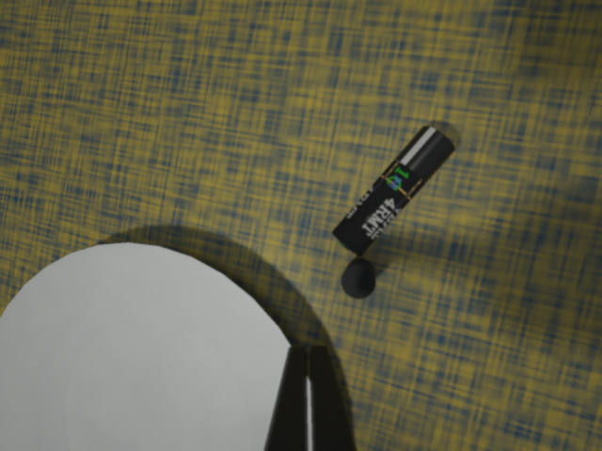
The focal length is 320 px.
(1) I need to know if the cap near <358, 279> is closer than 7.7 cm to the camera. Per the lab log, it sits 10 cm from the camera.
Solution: No.
